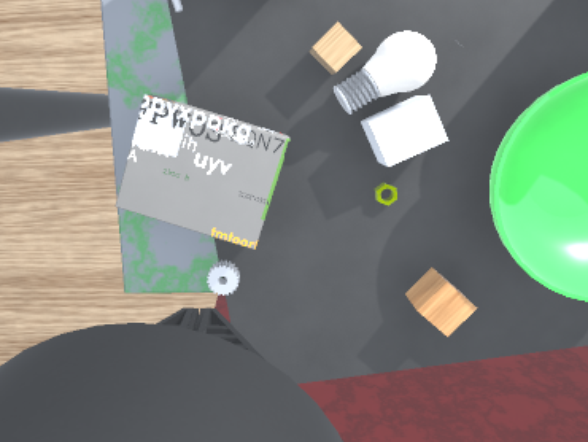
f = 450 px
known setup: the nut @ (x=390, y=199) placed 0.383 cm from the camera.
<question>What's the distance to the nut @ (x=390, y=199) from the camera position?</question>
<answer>That 0.383 cm doesn't fit this picture. I'd estimate 0.383 meters.</answer>
